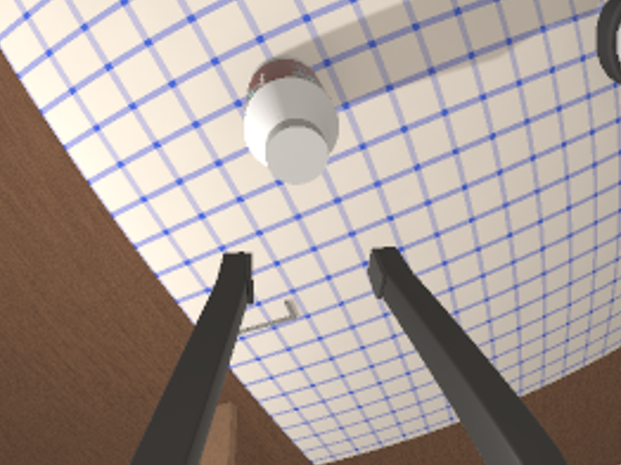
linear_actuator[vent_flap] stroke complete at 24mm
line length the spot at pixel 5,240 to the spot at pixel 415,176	1488mm
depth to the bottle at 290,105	215mm
